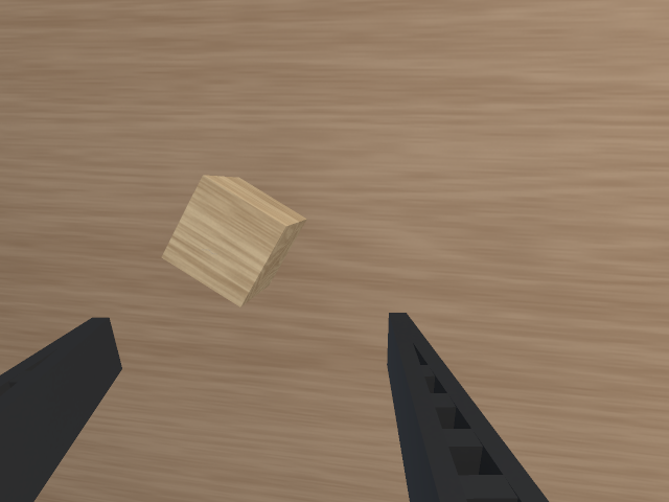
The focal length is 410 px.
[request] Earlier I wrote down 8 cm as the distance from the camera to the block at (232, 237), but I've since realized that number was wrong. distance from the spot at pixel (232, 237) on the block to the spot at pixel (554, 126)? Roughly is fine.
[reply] 11 cm
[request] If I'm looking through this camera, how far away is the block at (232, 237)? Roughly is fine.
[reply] 12 cm
